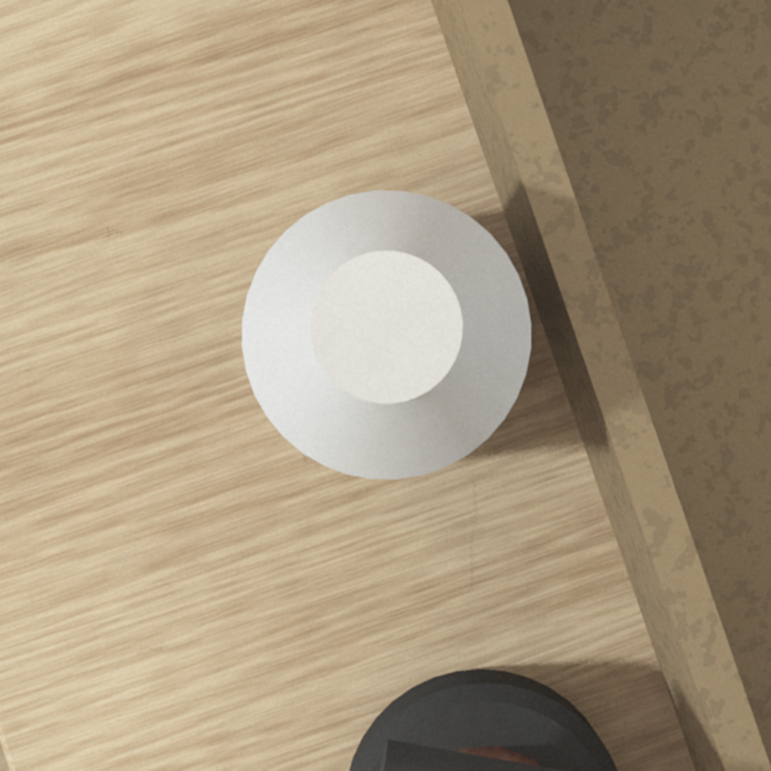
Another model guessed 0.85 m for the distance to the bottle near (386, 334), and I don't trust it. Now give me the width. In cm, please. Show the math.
Distance ≈ 43.0 cm
Edge pixels: (242, 334), (530, 334)
Span in pixels = 530 - 242 = 288 px
Focal length ≈ 1990 px
Real span = distance · span in pixels / focal length = 43.0 · 288 / 1990 = 6.2 cm
